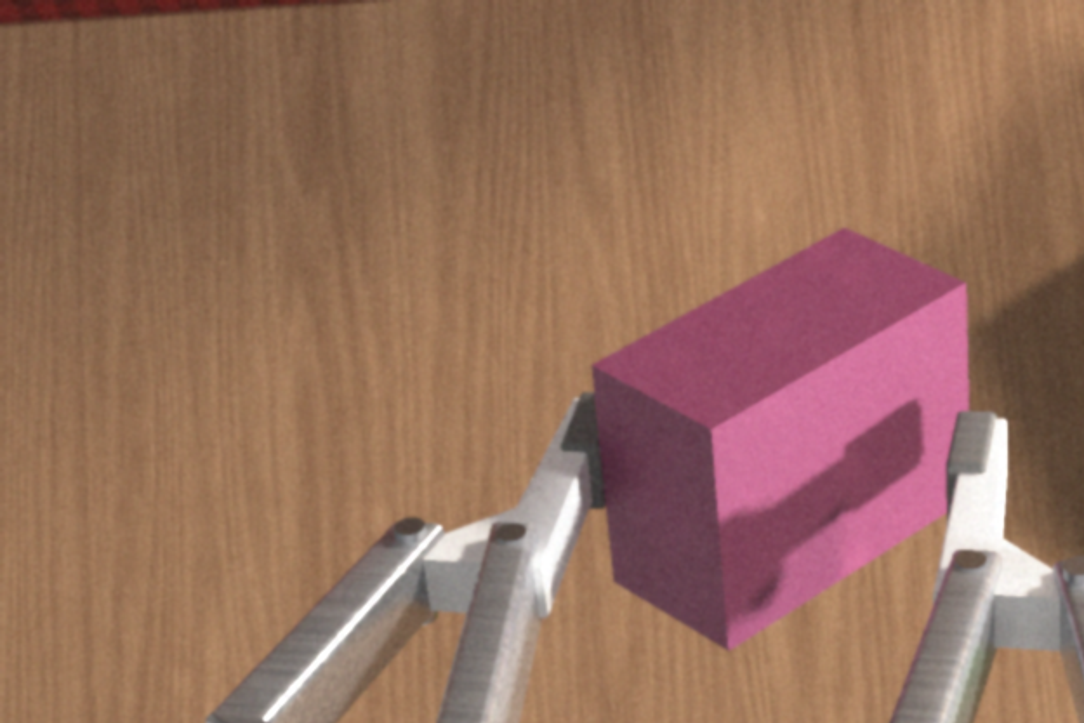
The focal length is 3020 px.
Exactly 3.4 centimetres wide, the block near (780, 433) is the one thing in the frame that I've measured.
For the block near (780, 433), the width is 3.4 centimetres.
